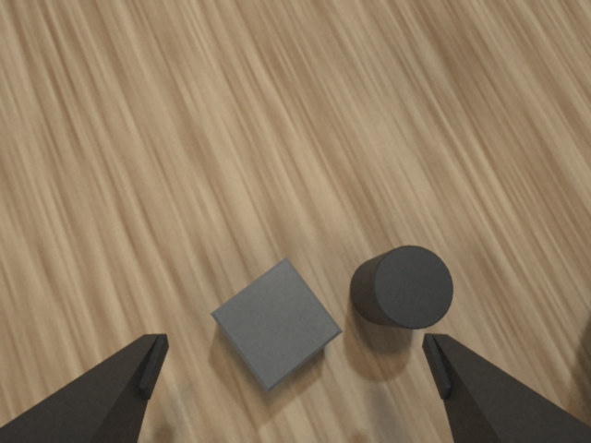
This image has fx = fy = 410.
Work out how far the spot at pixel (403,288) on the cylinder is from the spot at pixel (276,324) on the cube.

5 cm

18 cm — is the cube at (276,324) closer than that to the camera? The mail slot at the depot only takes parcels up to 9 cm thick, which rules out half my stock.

Yes

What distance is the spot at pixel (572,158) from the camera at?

20 cm

